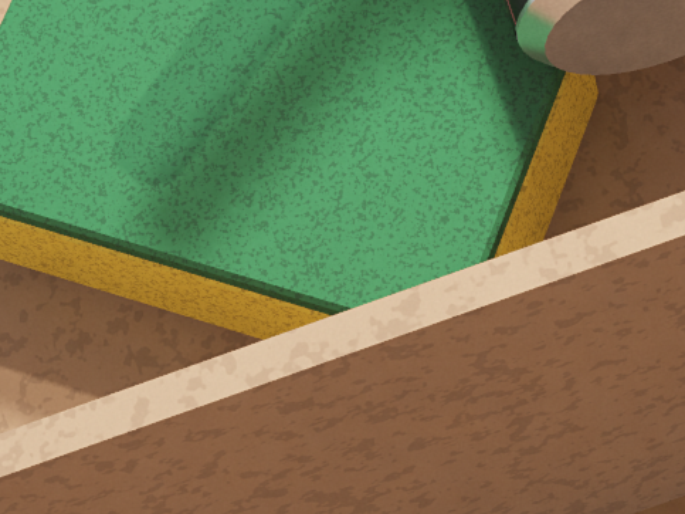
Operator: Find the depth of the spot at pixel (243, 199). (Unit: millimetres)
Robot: Looks like 506 millimetres.
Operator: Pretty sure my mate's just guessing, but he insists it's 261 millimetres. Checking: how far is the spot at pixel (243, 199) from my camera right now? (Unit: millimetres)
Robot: Approximately 506 millimetres.
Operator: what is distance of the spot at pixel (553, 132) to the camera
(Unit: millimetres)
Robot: Somewhere near 513 millimetres.
